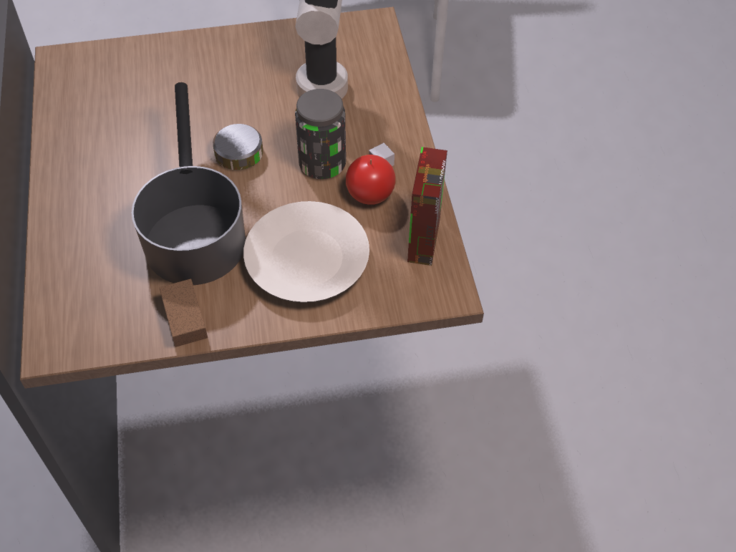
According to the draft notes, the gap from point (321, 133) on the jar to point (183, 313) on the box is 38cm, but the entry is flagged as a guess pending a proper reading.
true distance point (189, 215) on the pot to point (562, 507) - 110cm
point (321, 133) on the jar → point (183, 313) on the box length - 37cm
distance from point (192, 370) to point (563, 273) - 99cm
